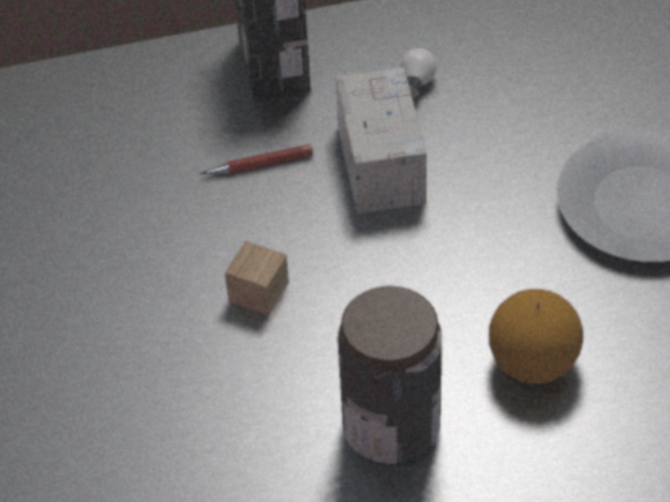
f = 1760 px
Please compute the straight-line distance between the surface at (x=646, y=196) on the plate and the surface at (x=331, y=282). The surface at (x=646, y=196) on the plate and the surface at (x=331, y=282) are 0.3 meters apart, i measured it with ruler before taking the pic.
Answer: 0.3 meters.
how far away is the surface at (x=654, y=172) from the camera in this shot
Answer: 1.62 meters.
